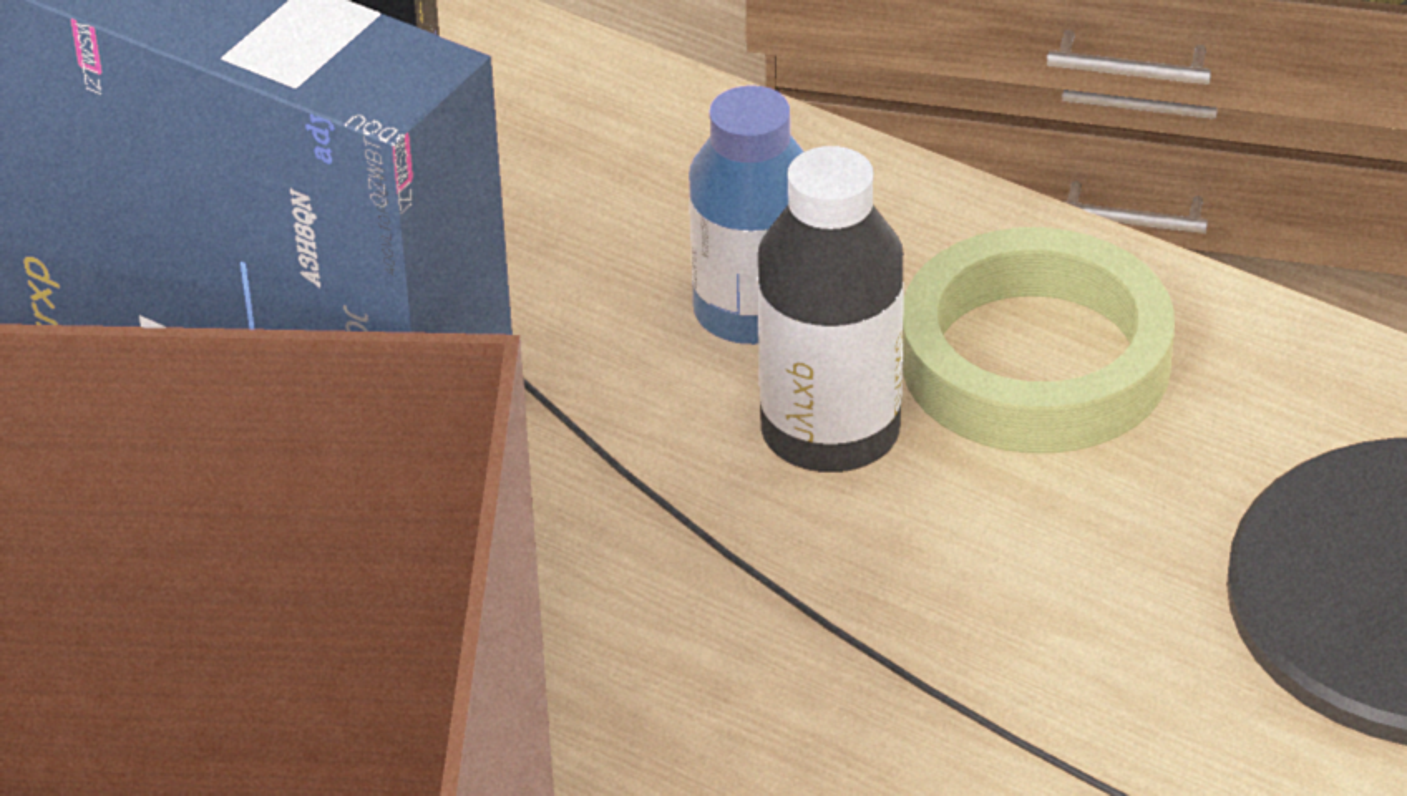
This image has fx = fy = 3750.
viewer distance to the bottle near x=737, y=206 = 1.4 meters
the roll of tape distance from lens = 1.4 meters
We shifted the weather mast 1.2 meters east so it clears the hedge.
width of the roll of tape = 0.1 meters
